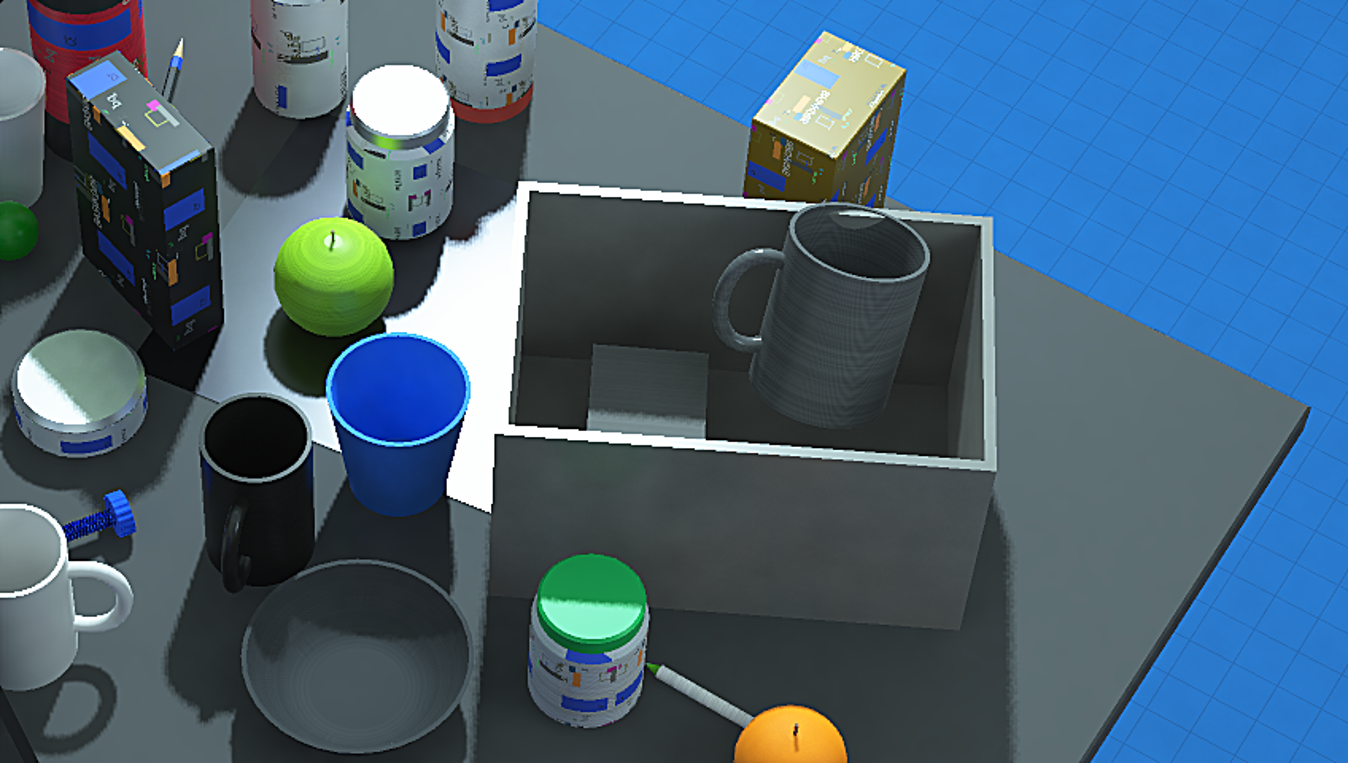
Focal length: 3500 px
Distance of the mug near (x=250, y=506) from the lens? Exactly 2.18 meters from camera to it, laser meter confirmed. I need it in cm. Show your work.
Distance = 218.0 cm, as given
Answer: 218.0 cm
